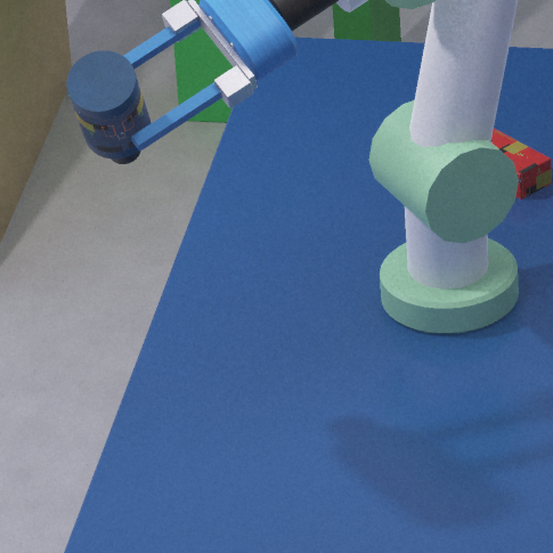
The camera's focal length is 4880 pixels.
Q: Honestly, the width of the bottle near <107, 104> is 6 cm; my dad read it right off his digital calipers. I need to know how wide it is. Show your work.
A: Real size = 6.0 cm (from the question)
No estimate is needed, so the answer is 6.0 cm.
